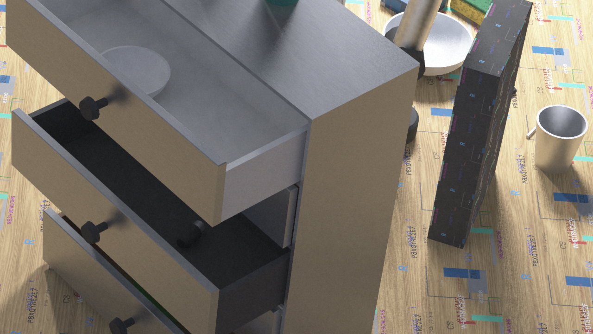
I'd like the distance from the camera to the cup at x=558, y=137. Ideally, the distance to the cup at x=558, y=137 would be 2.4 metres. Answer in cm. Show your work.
Physical span ≈ 10.0 cm
Opposite edges: (540, 168), (569, 107)
Span in pixels = √((569 − 540)² + (168 − 107)²) = 68 px
Focal length ≈ 1920 px
Distance from the camera = focal length × physical span ÷ span in pixels = 1920 × 10.0 ÷ 68 = 282.4 cm
